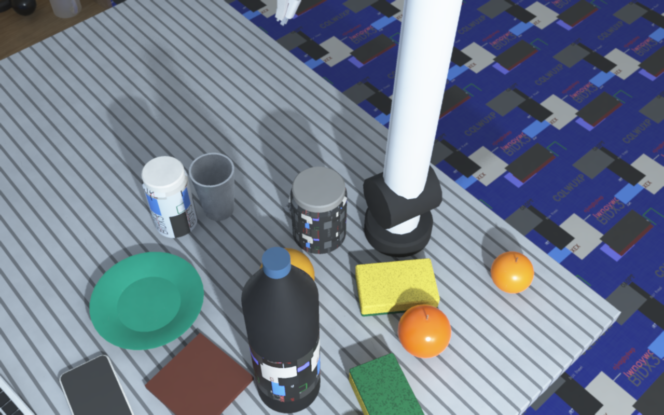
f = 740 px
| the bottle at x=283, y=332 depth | 81.2 cm. |
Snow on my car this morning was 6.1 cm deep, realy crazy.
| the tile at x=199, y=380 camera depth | 101.1 cm. |
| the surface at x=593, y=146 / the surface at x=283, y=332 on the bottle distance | 185.7 cm. |
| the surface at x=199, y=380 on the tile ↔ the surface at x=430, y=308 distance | 33.3 cm. |
